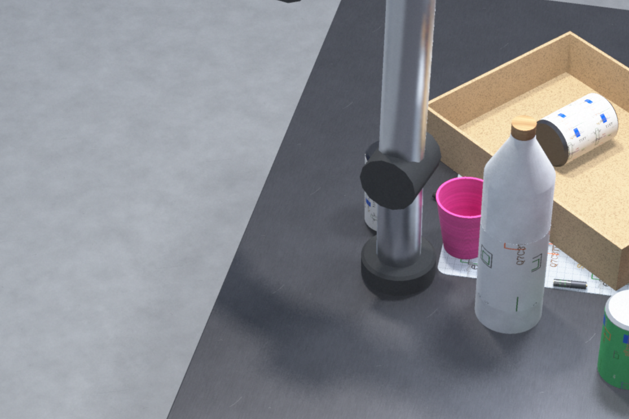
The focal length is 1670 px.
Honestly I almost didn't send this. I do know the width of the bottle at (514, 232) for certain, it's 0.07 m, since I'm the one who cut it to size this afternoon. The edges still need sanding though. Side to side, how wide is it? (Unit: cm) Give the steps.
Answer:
True size = 7.0 cm (from the question)
There's nothing to calculate: the width is 7.0 cm.
